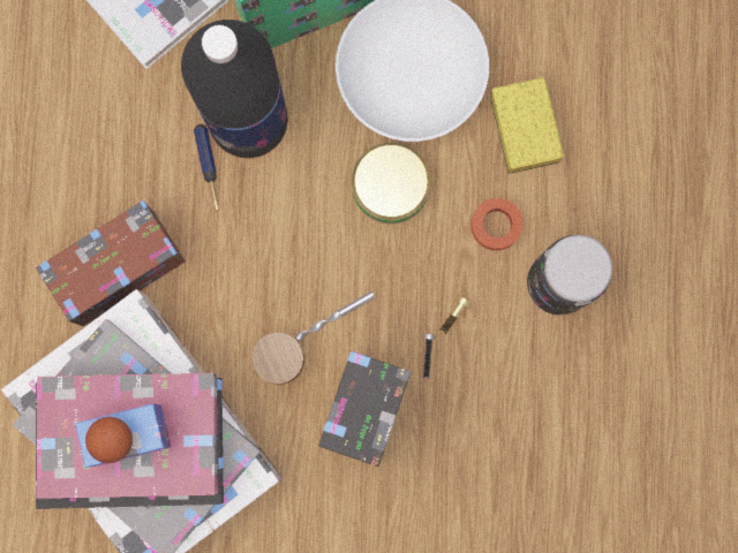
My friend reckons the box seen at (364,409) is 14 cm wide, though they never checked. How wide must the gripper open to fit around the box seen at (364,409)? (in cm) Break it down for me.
Depth ≈ 134.9 cm
Opposite edges: (334, 398), (394, 419)
Apparent span = √((394 - 334)² + (419 - 398)²) = 64 px
Focal length ≈ 1400 px
Physical span = depth · apparent span / focal length = 134.9 · 64 / 1400 = 6.2 cm
